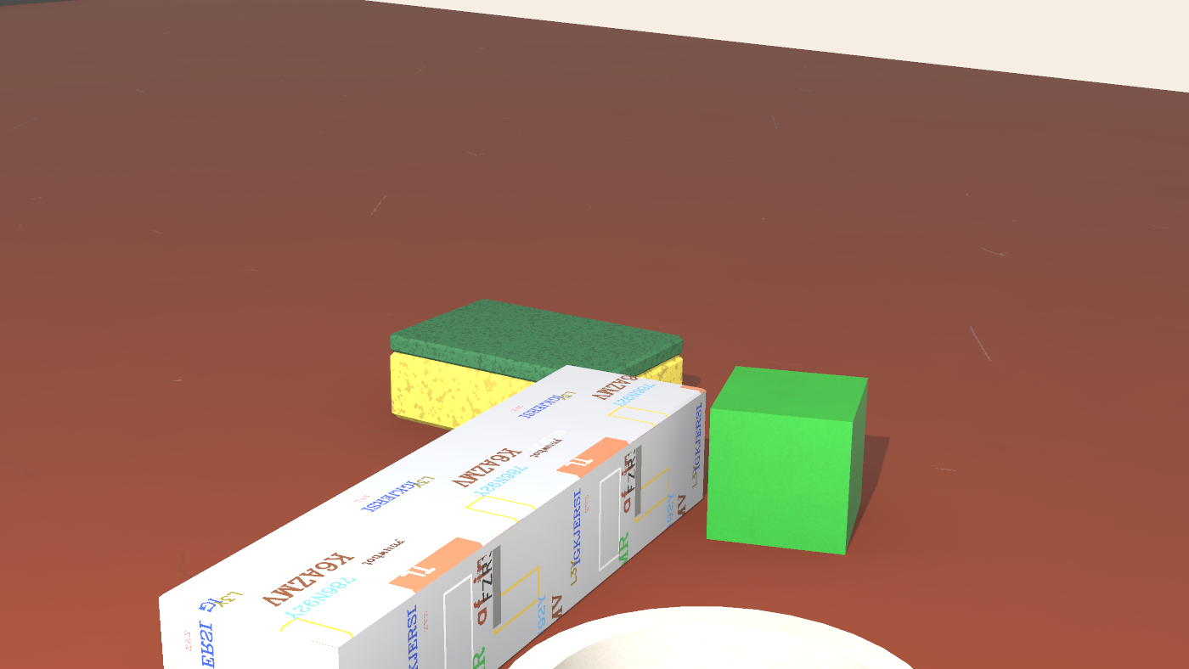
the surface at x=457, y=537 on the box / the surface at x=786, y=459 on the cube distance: 4.5 inches
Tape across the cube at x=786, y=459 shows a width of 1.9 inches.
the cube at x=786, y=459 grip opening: 1.9 inches
